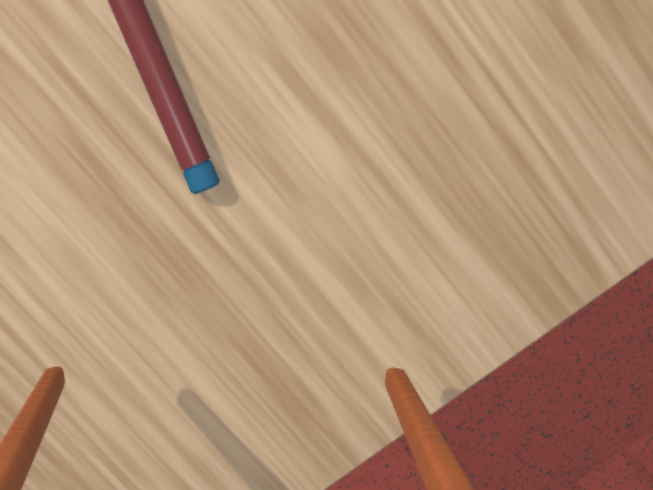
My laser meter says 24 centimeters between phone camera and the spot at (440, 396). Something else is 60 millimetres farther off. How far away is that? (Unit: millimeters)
300 millimetres
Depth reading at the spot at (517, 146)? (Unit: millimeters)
220 millimetres
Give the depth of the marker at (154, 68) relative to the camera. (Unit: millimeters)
172 millimetres
